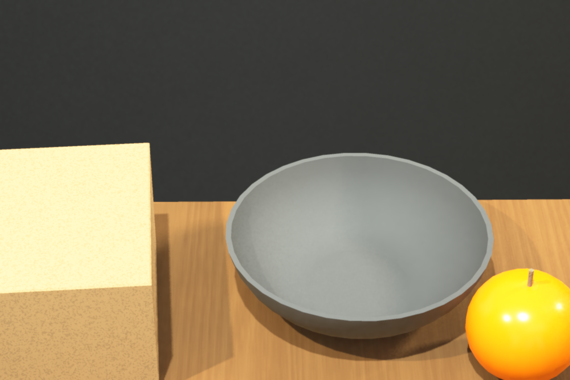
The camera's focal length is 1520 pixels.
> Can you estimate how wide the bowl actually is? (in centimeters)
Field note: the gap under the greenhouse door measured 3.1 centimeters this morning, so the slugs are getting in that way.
14.3 centimeters.
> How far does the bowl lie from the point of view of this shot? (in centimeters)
88.1 centimeters.
